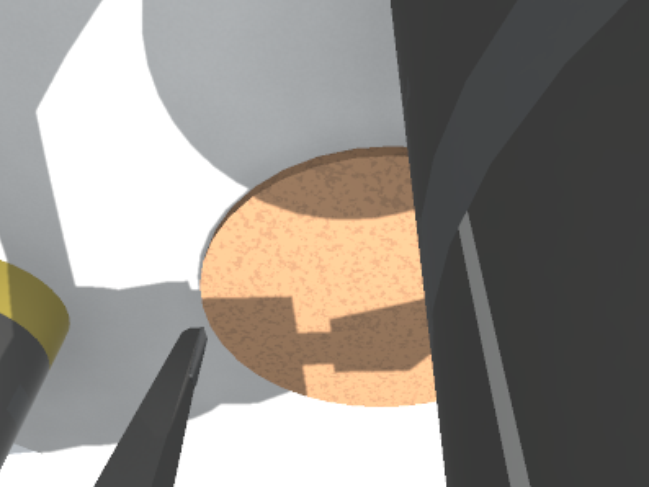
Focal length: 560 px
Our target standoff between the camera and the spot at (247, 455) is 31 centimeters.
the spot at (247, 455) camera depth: 23 centimeters
